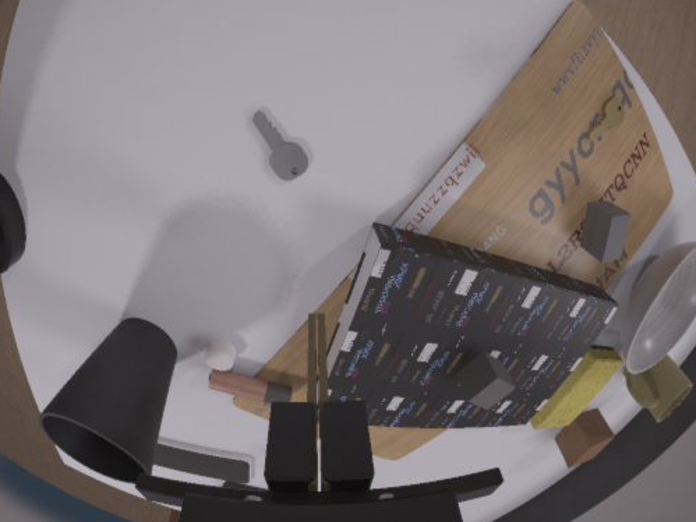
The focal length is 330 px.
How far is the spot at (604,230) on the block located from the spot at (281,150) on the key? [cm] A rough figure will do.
22 centimetres
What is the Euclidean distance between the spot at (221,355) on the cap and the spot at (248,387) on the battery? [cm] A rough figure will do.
3 centimetres
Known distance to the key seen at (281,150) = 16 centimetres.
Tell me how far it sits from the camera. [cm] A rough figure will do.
16 centimetres
